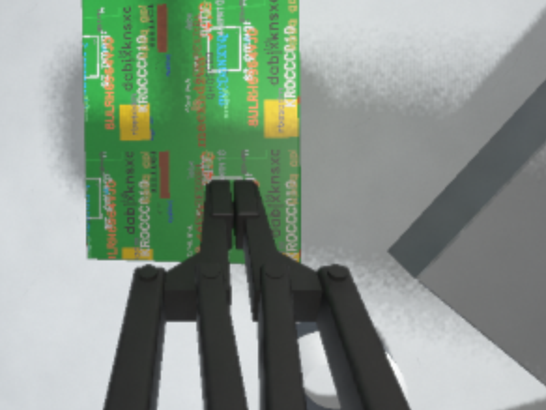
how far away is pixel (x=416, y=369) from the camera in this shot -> Around 24.9 cm.
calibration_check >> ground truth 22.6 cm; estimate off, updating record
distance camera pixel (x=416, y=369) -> 22.6 cm.
